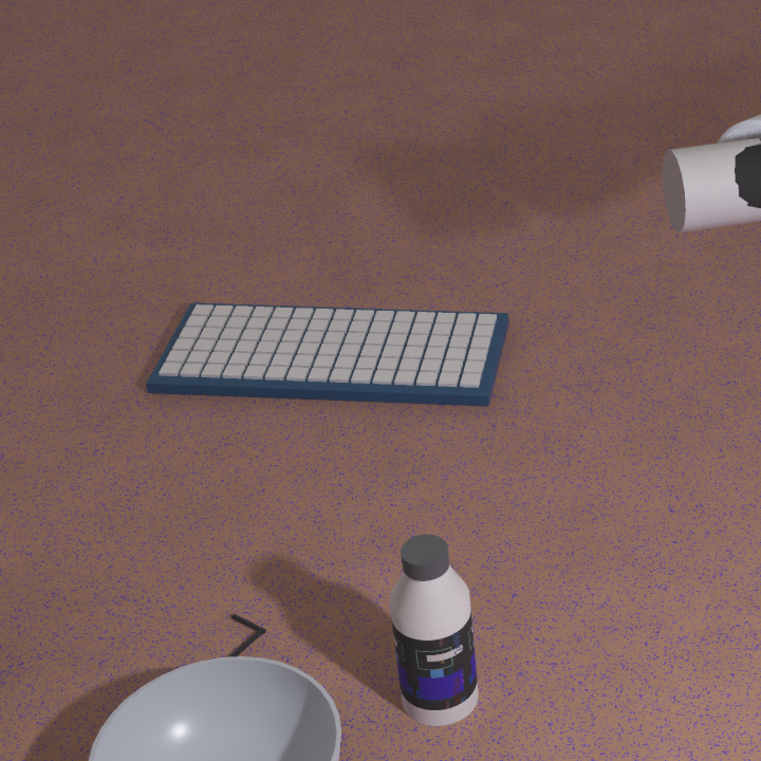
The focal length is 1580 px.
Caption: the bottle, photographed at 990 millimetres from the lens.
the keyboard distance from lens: 1369 millimetres.
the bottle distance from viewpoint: 990 millimetres.
